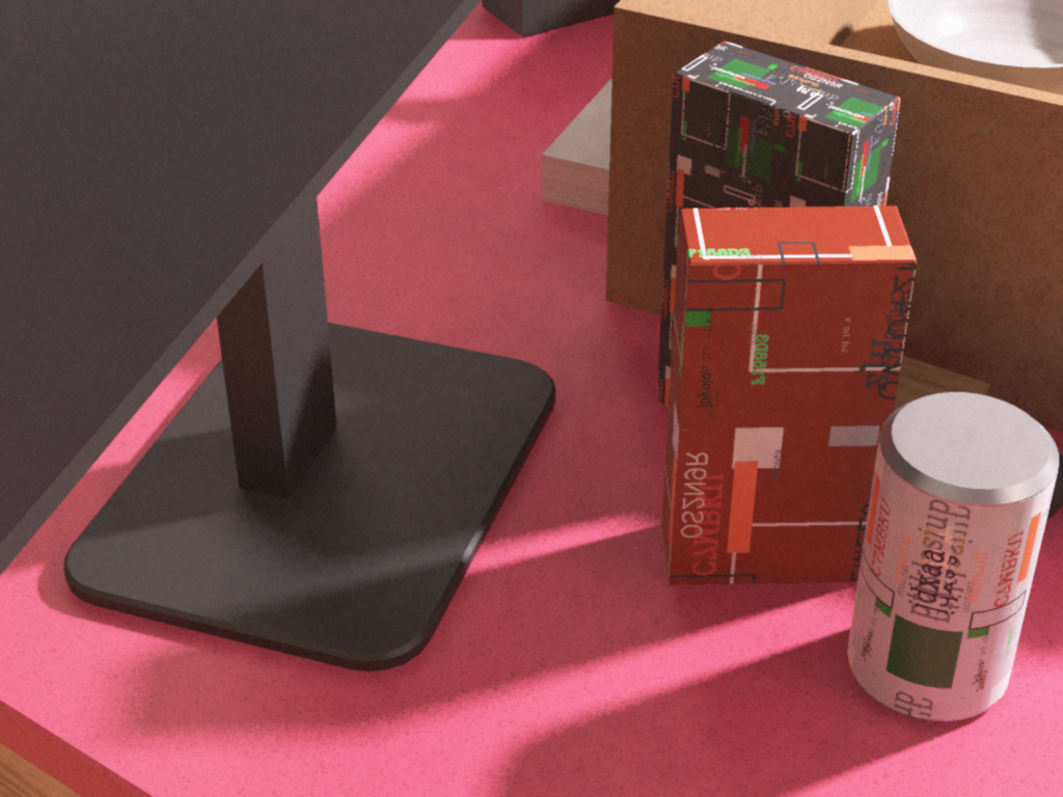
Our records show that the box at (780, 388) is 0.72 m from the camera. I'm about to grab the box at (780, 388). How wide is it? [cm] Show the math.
Depth = 72.0 cm (from the question)
Opposite edges: (670, 389), (894, 401)
Size in pixels = √((894 − 670)² + (401 − 389)²) = 224 px
Focal length ≈ 1770 px
Actual size = depth × size in pixels / focal length = 72.0 × 224 / 1770 = 9.1 cm
